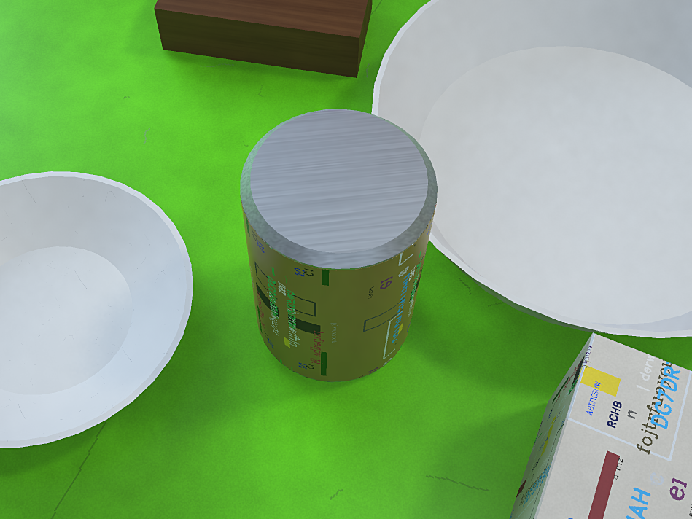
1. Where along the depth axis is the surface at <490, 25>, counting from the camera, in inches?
18.8in.
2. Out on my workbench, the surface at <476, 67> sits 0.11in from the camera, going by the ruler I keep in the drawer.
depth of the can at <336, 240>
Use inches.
11.5in.
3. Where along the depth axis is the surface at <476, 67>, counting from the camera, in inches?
About 19in, going by the photo. Is 0.11in a typo?
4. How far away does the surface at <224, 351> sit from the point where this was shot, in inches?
15.3in.
